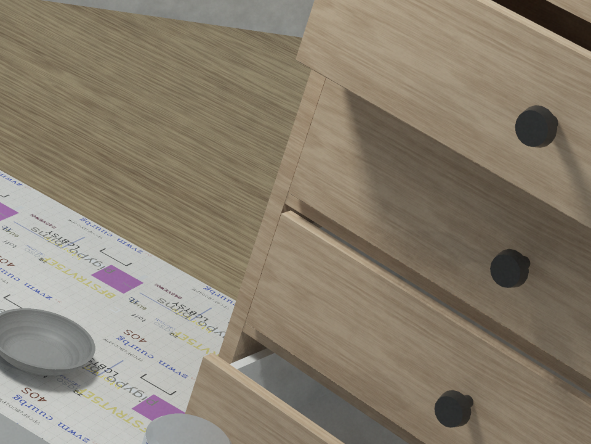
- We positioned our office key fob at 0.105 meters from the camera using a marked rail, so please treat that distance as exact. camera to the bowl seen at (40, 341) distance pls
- 1.487 meters
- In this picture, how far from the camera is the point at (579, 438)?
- 1.187 meters
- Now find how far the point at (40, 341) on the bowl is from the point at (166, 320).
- 0.148 meters
